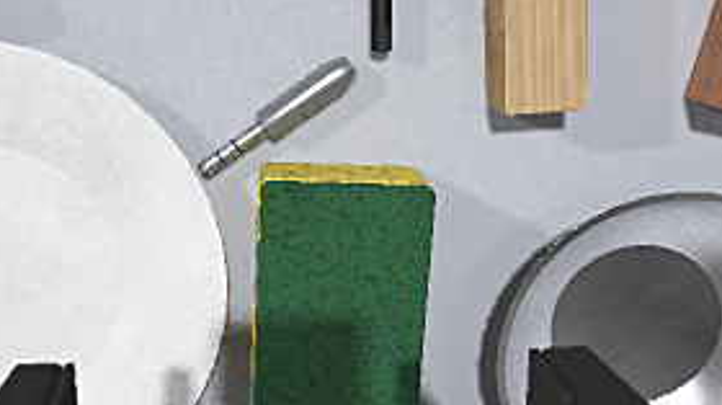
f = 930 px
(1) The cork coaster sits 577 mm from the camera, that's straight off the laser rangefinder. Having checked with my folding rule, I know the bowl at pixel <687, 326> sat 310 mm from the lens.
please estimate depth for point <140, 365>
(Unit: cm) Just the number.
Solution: 28.6
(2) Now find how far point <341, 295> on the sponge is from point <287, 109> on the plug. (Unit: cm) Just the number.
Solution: 5.5
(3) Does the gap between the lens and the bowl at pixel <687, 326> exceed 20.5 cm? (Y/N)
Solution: Y
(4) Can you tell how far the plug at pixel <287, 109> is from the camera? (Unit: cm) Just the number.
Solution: 26.9
